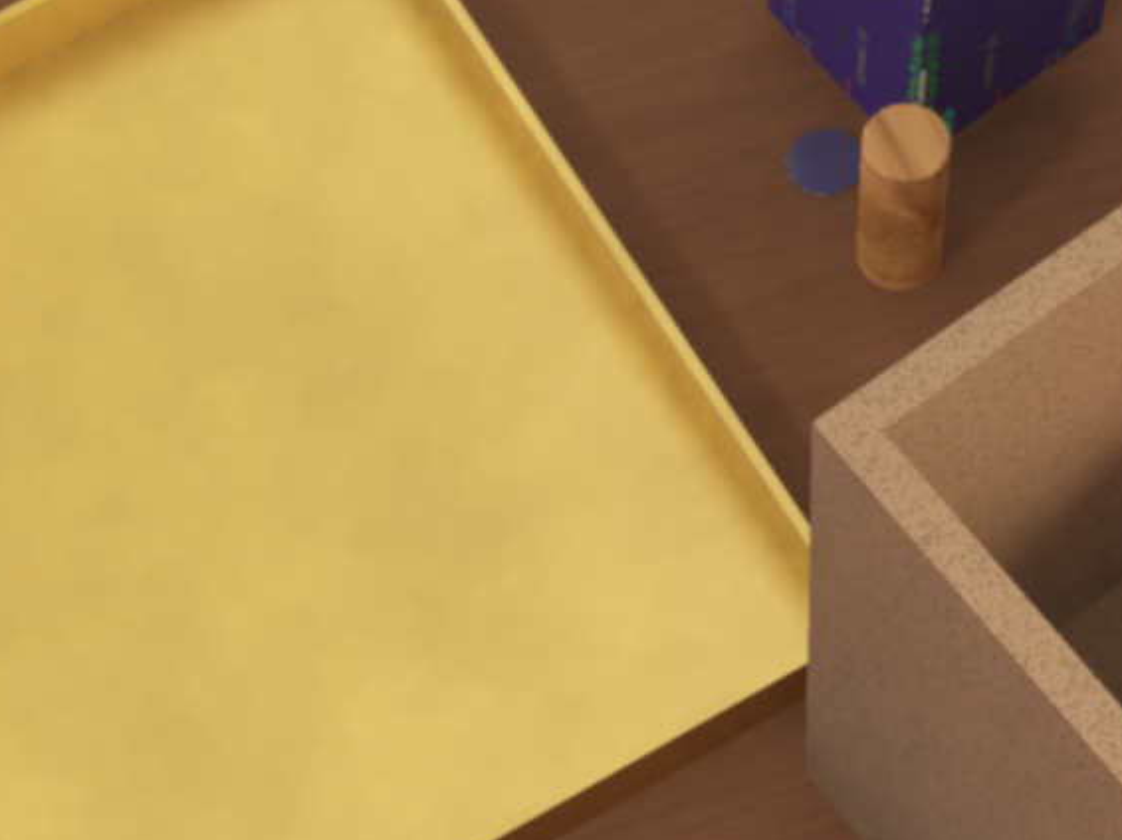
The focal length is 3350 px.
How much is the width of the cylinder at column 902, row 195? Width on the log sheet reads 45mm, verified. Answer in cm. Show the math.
Real span: about 4.5 cm (your figure)
Answer: 4.5 cm
